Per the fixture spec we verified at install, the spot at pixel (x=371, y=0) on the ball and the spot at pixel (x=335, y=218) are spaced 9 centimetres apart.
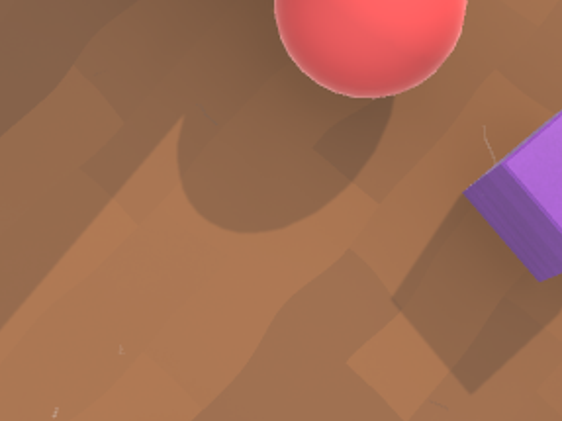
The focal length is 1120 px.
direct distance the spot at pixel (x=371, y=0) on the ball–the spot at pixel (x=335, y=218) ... 9 centimetres.
